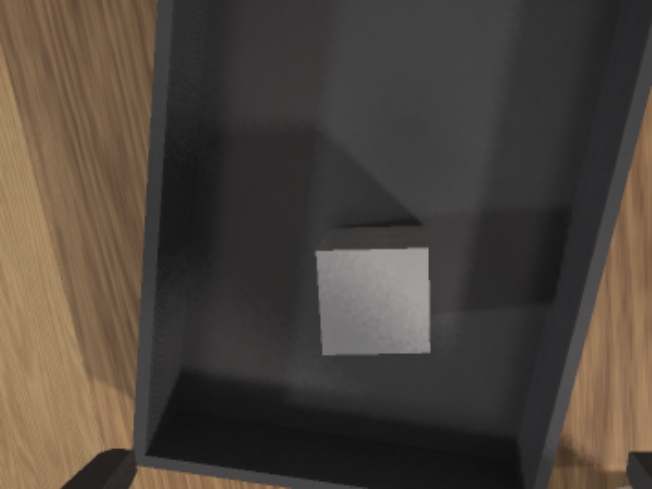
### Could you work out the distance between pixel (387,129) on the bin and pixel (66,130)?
18.6 centimeters

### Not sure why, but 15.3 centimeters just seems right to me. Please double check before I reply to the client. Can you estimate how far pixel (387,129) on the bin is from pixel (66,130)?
18.6 centimeters

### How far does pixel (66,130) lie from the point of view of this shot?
36.1 centimeters

